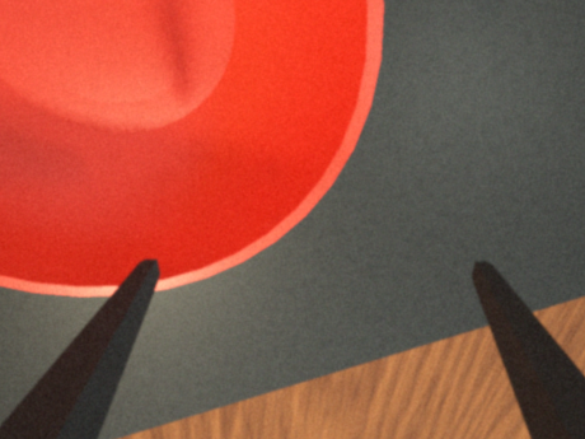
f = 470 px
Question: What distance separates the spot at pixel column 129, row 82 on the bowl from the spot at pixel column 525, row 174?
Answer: 133 millimetres.

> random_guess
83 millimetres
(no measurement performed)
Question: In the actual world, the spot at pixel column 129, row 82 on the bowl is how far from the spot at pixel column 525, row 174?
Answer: 133 millimetres.

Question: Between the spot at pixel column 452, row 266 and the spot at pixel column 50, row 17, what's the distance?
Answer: 155 millimetres.

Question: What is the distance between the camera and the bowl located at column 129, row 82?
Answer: 121 millimetres.

